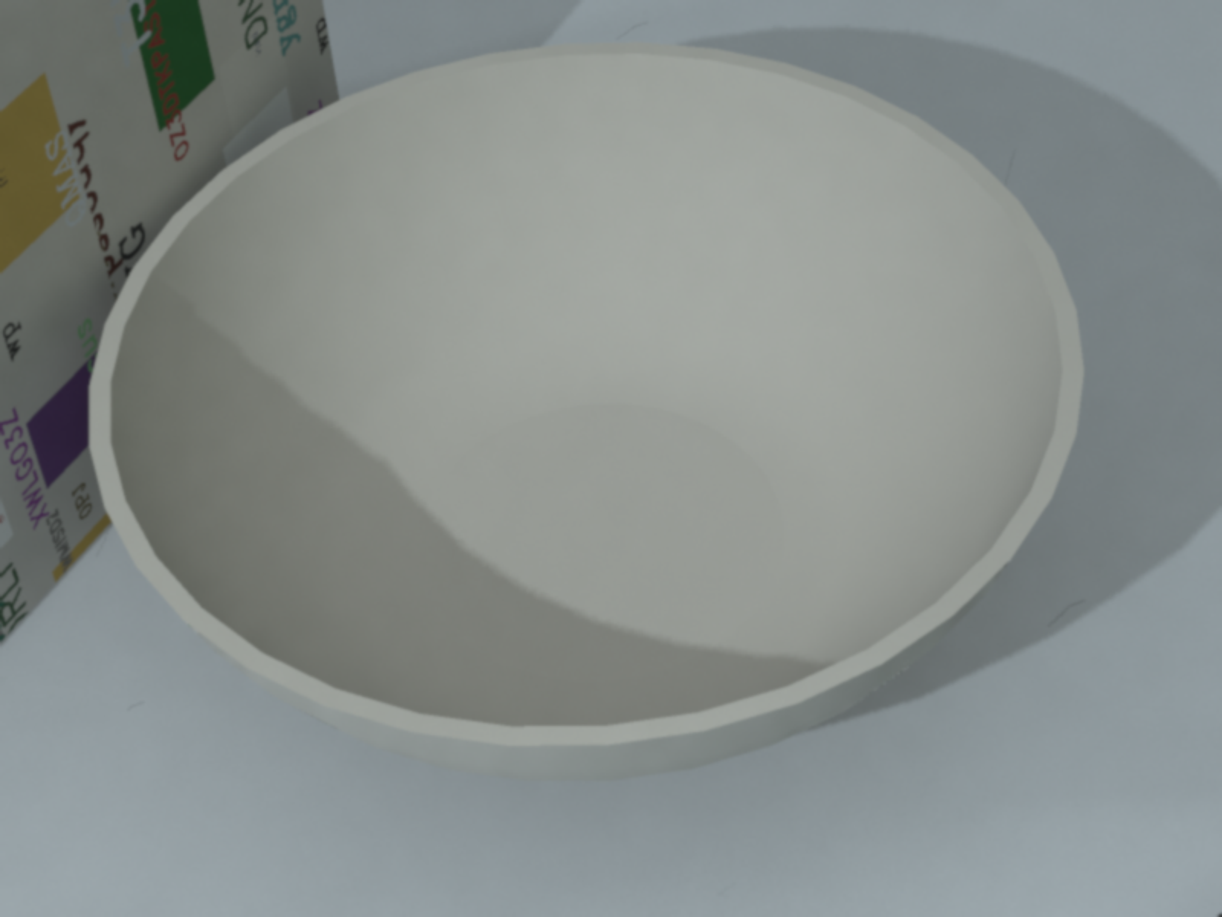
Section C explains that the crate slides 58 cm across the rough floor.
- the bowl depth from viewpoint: 41.3 cm
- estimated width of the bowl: 13.9 cm
